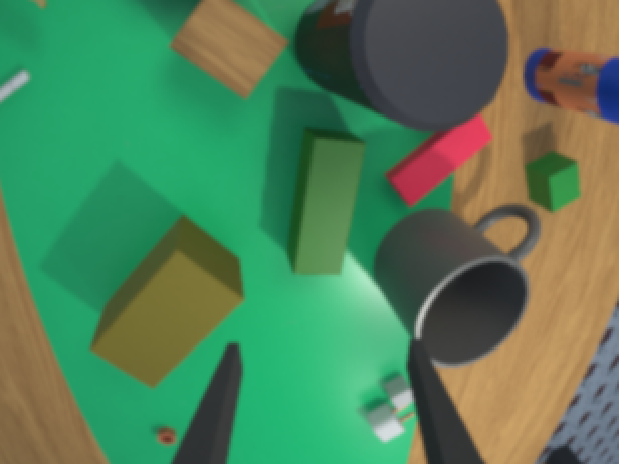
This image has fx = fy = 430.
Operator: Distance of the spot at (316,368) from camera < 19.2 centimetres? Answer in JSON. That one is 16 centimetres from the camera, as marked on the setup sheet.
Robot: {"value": true}
